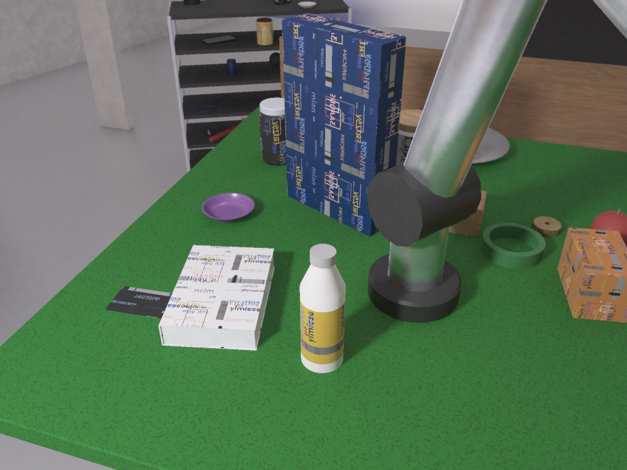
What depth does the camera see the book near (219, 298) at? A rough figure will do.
82 cm
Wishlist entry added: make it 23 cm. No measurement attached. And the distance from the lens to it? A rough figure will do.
82 cm
